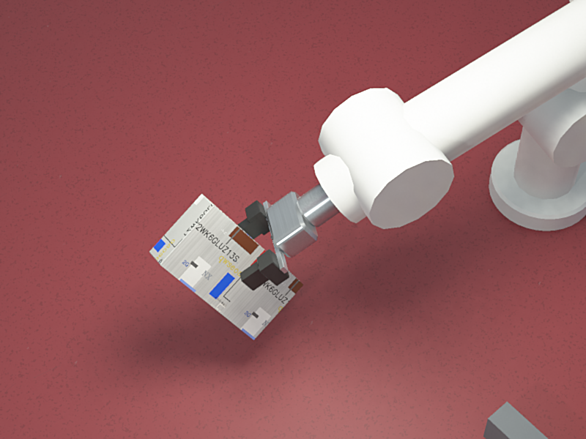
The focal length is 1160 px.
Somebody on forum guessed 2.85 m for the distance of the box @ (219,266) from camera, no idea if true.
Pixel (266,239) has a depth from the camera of 1.57 m.
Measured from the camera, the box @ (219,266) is 1.34 m away.
